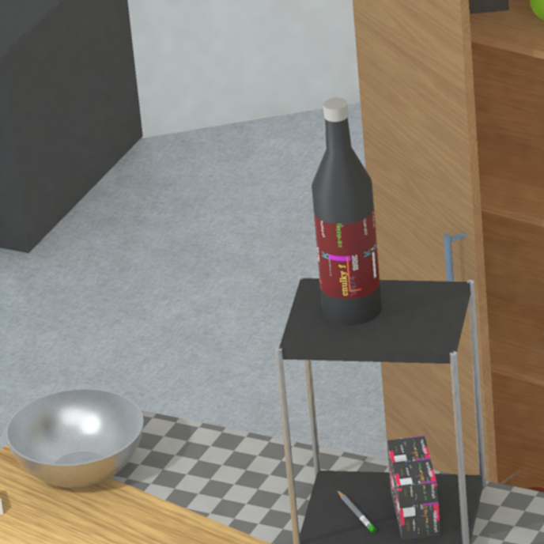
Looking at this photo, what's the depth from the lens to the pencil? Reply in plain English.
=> In camera coordinates, the pencil has a depth of 5.23 m.
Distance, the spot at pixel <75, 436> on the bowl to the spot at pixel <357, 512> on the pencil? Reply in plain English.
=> A straight line from the spot at pixel <75, 436> on the bowl to the spot at pixel <357, 512> on the pencil would be 0.45 m long.
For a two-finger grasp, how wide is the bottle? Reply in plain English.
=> The bottle measures 0.07 m across.
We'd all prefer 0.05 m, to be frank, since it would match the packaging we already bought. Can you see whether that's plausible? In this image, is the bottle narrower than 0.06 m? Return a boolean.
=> false
